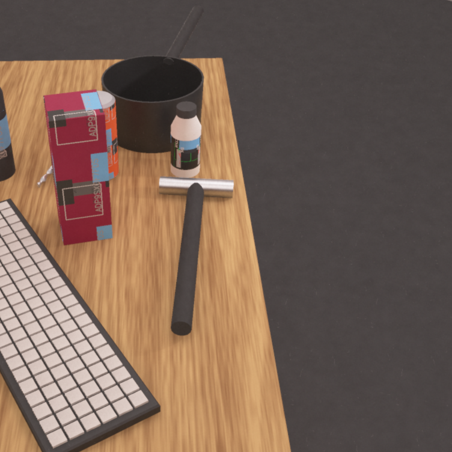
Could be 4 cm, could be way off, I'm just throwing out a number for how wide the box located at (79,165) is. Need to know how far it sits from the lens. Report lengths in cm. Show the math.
Physical span ~ 7.2 cm
Edges: (52, 170), (108, 163)
Span in the image = sqrt((108 - 52)**2 + (170 - 163)**2) = 56 px
Focal length ~ 690 px
Depth = focal length * physical span / span in the image = 690 * 7.2 / 56 = 88.7 cm
